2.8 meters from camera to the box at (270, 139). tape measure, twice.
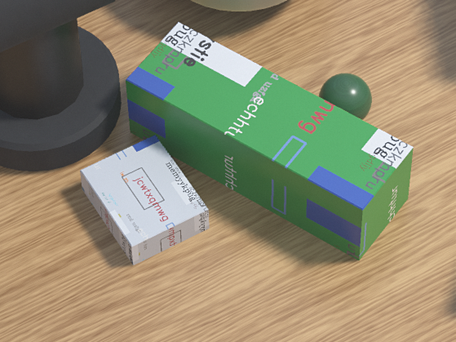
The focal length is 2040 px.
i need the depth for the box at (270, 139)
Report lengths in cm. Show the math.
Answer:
Distance = 280.0 cm (from the question)
There's nothing to calculate: the depth is 280.0 cm.
